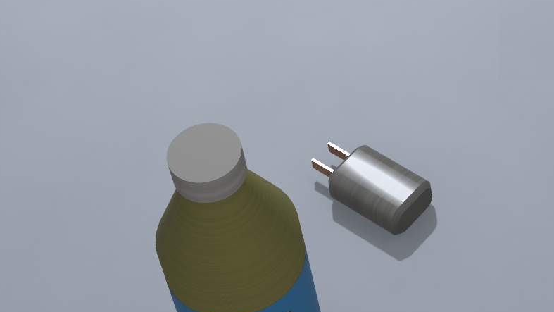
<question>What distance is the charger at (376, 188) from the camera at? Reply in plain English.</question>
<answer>The charger at (376, 188) sits about 34.9 inches away.</answer>
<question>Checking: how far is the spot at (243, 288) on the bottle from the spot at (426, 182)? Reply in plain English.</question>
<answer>roughly 7.1 inches</answer>
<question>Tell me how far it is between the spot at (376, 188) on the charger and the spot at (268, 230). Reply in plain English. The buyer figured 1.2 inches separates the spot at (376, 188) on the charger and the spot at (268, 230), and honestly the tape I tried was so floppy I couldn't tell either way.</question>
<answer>Close to 6.5 inches.</answer>
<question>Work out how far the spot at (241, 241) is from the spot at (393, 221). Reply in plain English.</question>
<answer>About 6.6 inches, straight-line.</answer>
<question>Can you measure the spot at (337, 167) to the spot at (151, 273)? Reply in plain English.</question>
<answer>Approximately 4.2 inches.</answer>
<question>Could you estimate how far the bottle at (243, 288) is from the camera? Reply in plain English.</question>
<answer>28.9 inches from the camera.</answer>
